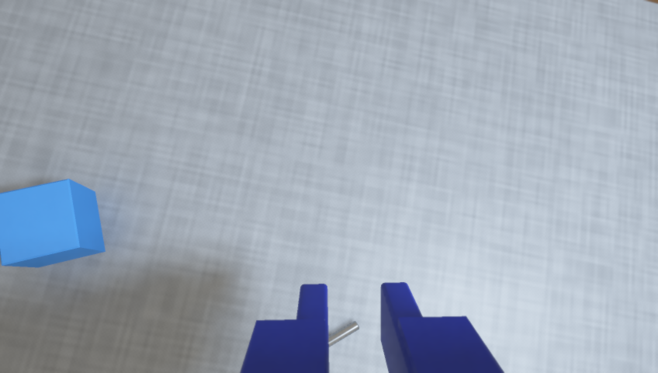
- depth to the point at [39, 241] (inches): 8.8
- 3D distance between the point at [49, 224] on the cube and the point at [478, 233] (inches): 9.9
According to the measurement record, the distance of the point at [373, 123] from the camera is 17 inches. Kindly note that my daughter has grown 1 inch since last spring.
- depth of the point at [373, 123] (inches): 17
